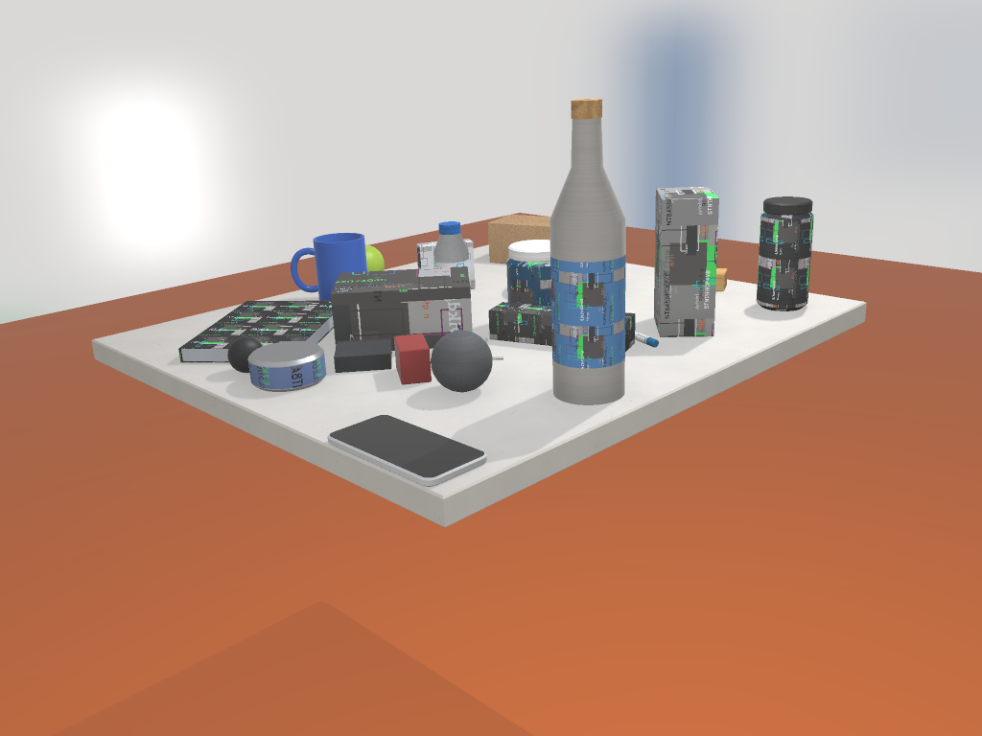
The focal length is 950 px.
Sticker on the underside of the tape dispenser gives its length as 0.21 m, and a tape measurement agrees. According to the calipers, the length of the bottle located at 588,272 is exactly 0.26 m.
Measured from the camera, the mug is 1.169 m away.
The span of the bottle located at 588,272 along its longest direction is 0.26 m.
